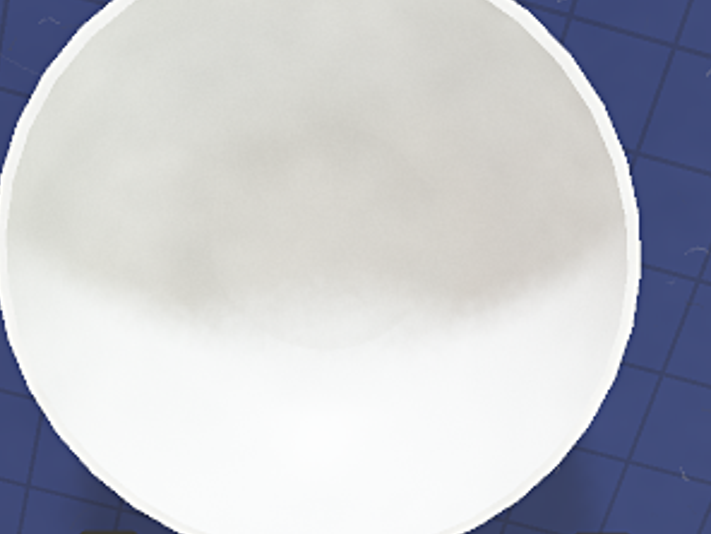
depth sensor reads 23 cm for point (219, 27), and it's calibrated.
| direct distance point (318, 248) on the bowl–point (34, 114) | 7.7 cm |
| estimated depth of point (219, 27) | 23 cm |
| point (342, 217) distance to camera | 25.8 cm |
